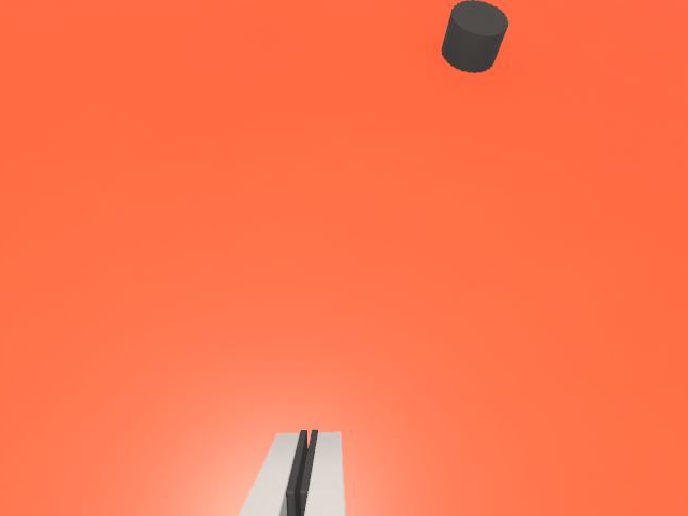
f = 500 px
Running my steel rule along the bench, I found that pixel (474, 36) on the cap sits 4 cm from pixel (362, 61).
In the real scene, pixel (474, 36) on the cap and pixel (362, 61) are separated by 4 cm, point to point.
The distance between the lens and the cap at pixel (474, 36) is 17 cm.
